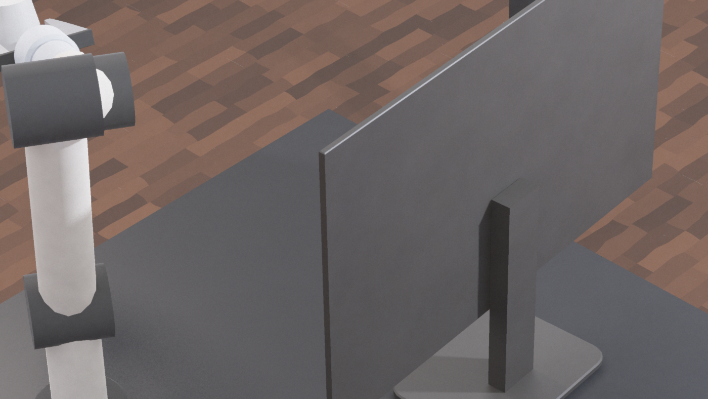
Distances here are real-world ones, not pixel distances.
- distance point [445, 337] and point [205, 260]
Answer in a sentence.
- I get 0.45 metres.
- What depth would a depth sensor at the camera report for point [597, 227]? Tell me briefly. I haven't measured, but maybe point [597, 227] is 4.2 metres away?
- Roughly 4.11 metres from the viewpoint.
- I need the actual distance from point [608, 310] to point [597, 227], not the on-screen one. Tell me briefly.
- Approximately 1.14 metres.
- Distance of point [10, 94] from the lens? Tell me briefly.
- Approximately 2.38 metres.
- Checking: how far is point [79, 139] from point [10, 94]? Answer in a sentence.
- I get 0.1 metres.
